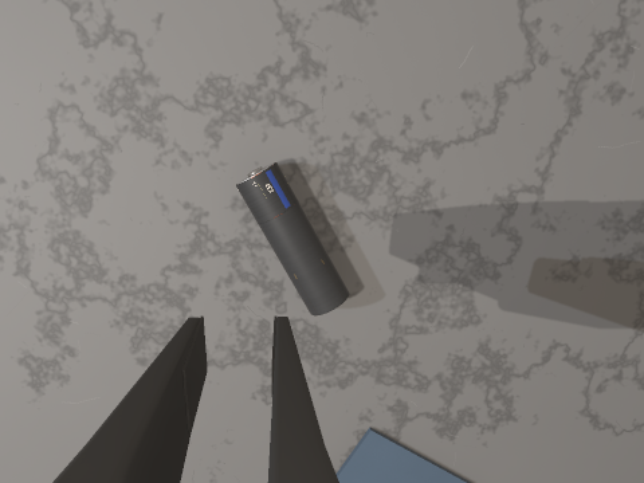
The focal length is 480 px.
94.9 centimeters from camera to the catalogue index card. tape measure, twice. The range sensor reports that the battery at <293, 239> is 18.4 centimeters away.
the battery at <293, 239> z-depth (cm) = 18.4
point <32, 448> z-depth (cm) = 21.1
